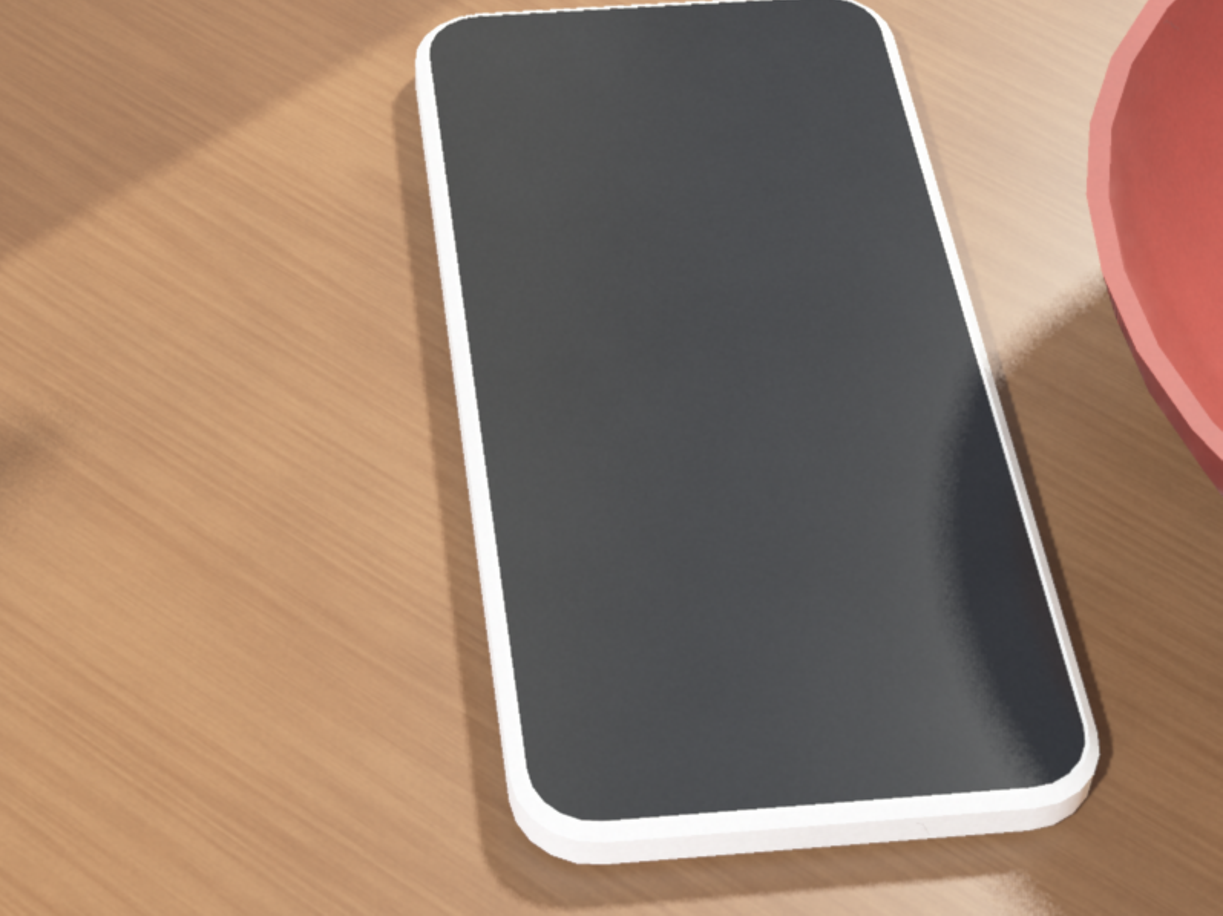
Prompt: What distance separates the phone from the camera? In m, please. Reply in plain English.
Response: Around 0.415 meters.

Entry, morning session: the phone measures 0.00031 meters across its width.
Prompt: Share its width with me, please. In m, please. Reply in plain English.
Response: 0.00031 meters can't be right. It looks like about 0.076 meters.

